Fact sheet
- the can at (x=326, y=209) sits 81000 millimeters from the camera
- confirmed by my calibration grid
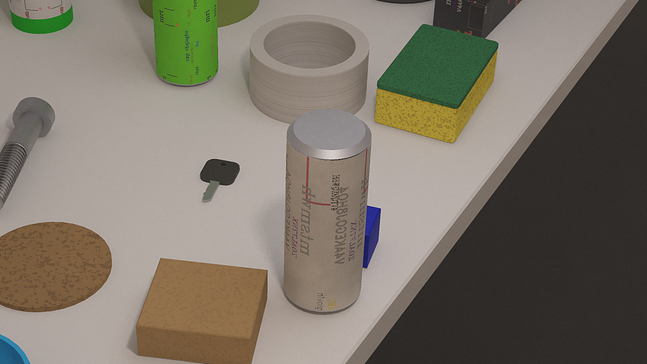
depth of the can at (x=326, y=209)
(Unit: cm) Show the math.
81000 millimeters can't be right, so I'll go by the picture.
Physical size ≈ 5.2 cm
Edges: (285, 209), (366, 211)
Apparent size = sqrt((366 - 285)^2 + (211 - 209)^2) = 81 px
Focal length ≈ 1240 px
Distance from the camera = focal length * physical size / apparent size = 1240 * 5.2 / 81 = 79.6 cm
